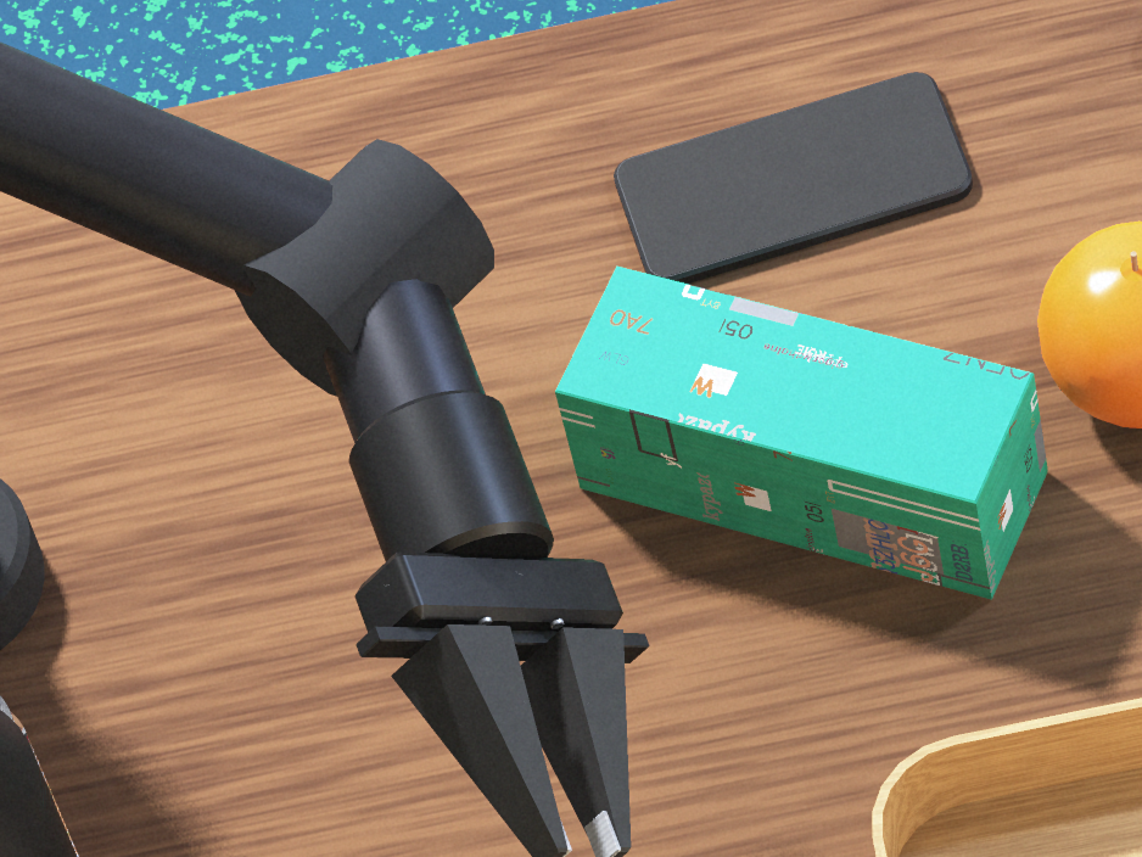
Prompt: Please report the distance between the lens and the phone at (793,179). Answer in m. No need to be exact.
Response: 2.5 meters

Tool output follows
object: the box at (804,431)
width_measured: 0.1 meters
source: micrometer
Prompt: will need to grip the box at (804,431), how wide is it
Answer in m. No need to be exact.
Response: 0.1 meters

